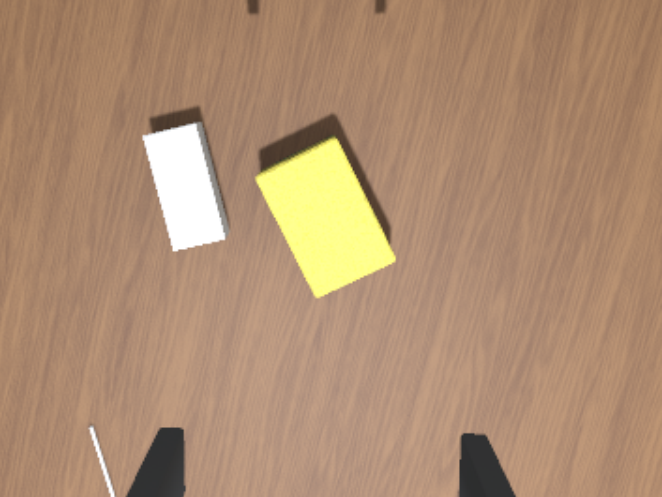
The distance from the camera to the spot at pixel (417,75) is 0.431 meters.
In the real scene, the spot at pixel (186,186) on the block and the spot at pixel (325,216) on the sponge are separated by 0.108 meters, point to point.
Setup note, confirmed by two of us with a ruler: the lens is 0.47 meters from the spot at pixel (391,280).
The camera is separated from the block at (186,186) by 0.421 meters.
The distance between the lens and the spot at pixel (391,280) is 0.47 meters.
